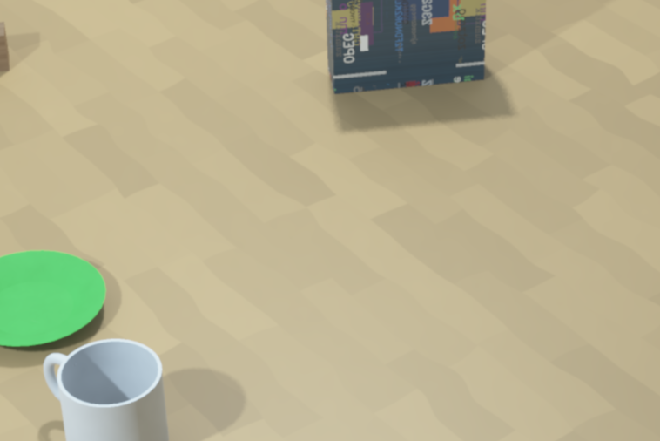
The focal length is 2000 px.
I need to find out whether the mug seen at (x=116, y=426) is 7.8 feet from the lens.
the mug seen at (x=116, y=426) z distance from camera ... 5.6 feet
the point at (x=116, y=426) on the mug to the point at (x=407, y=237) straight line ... 1.4 feet
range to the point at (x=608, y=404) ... 5.9 feet
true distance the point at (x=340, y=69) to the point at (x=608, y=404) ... 1.9 feet
